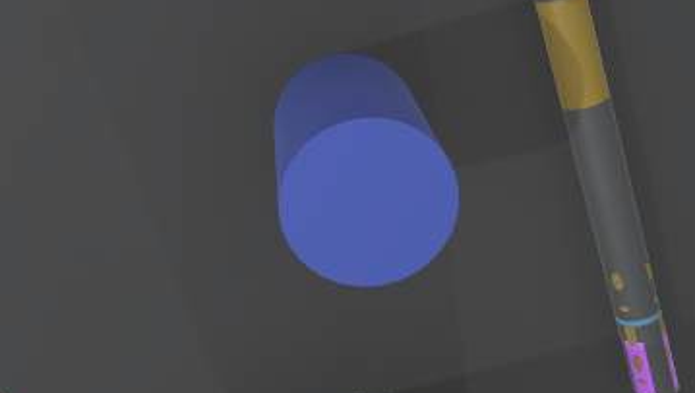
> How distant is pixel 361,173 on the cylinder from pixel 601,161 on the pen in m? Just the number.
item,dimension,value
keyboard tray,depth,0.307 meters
0.075
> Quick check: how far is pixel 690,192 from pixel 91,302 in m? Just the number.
0.149
